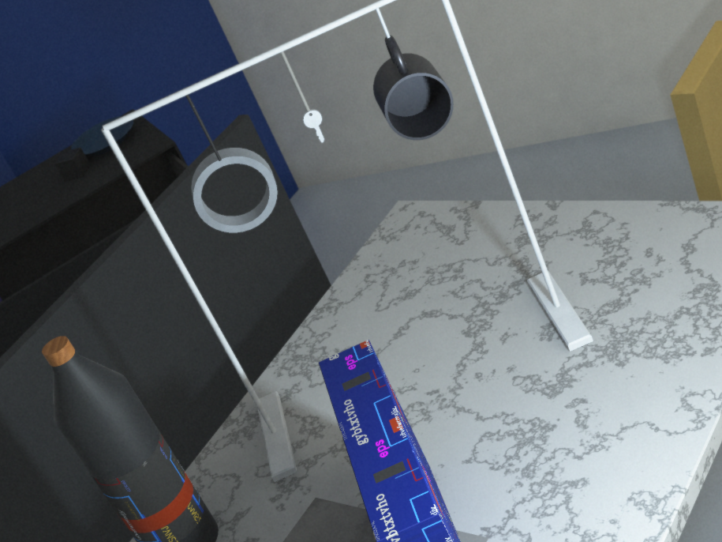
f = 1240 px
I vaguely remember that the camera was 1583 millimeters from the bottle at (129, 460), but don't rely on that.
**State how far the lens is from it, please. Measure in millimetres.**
Roughly 1337 millimeters from the viewpoint.

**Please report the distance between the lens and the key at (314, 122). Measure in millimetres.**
1352 millimeters from the camera.

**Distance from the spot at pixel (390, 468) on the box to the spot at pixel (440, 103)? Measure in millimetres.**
Approximately 444 millimeters.

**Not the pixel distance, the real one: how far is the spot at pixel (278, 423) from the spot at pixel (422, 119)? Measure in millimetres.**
About 432 millimeters apart.

